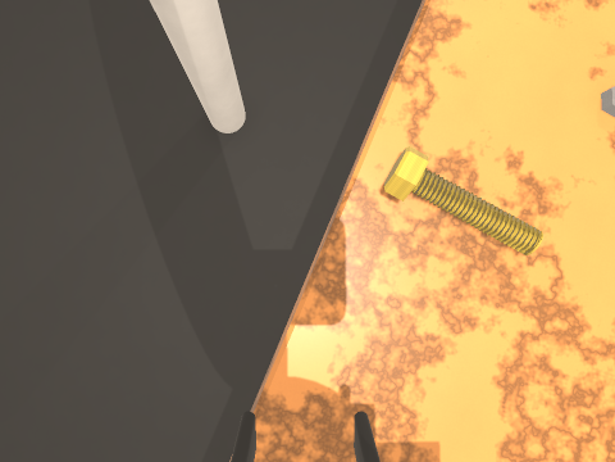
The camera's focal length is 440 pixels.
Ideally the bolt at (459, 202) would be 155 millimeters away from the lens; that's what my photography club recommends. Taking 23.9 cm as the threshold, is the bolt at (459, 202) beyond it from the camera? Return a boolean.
False

